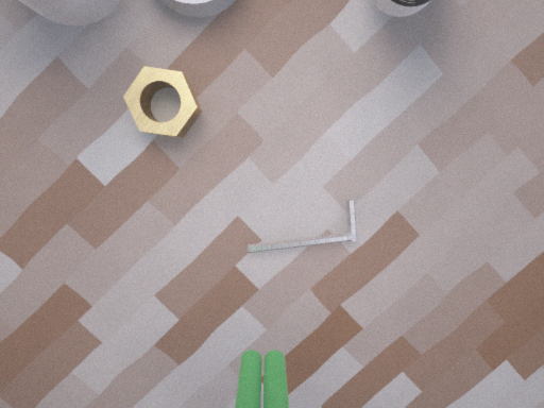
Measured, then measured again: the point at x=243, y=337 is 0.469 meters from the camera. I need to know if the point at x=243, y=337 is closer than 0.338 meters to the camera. No
